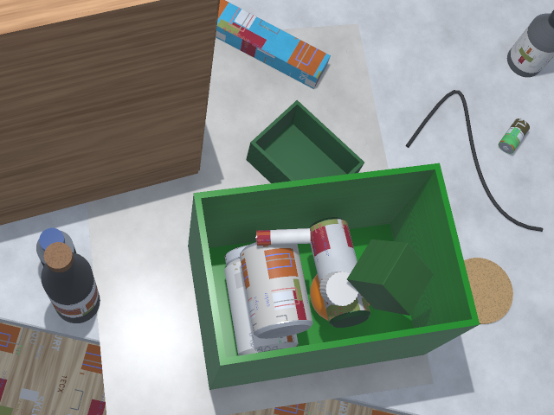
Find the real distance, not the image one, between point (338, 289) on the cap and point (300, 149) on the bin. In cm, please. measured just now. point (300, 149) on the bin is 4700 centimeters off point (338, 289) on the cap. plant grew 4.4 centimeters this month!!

4700 centimeters can't be right. It looks like about 30.4 centimeters.

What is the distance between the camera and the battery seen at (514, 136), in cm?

roughly 128.3 centimeters

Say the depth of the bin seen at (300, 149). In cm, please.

roughly 125.6 centimeters

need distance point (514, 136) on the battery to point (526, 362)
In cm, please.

roughly 33.6 centimeters

